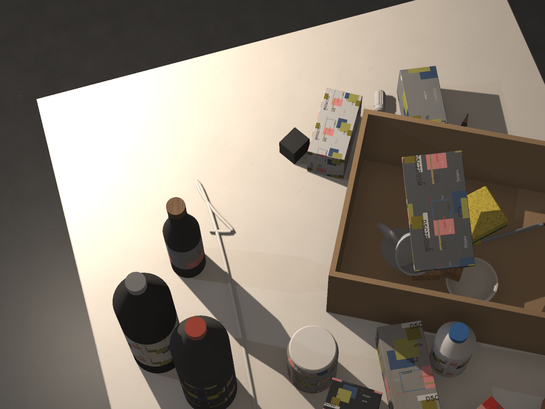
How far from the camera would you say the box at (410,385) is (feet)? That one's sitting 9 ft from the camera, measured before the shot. 9 ft
